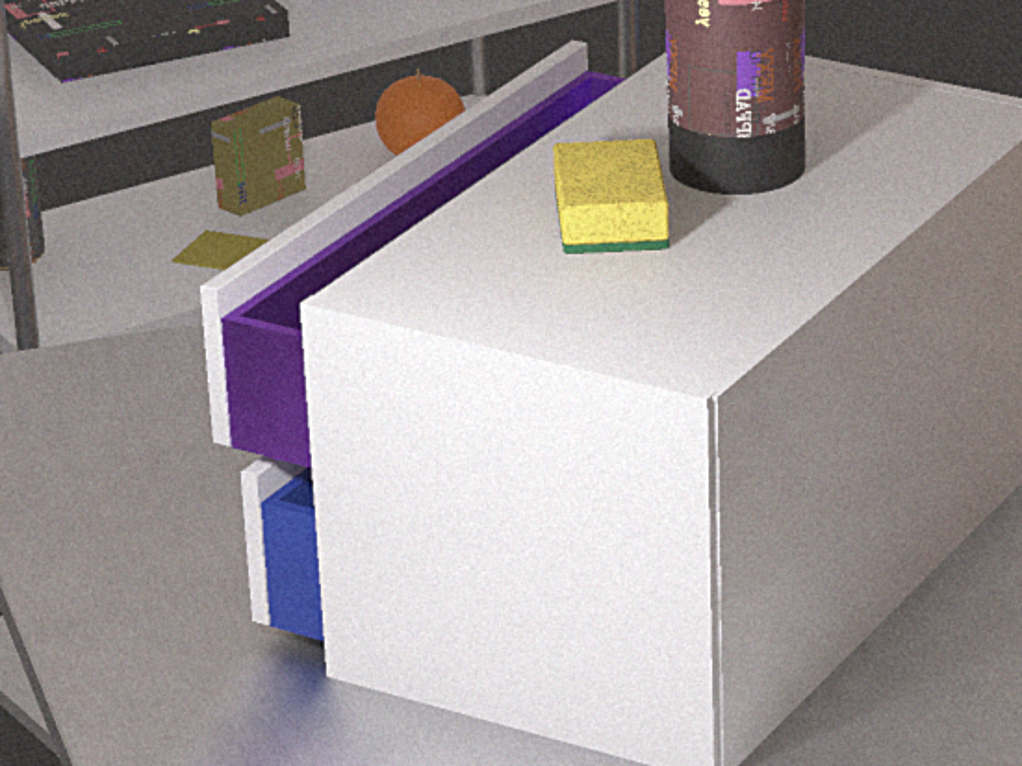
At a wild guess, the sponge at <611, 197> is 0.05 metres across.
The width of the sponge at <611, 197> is 0.07 metres.
